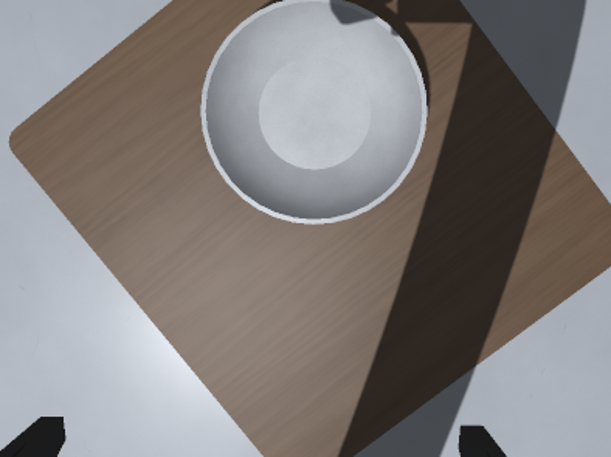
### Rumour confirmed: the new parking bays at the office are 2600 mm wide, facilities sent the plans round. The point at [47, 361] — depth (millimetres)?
451

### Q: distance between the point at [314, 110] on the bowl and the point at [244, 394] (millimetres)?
198

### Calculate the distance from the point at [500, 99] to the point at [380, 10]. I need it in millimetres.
97

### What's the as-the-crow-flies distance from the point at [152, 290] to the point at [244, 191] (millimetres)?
103

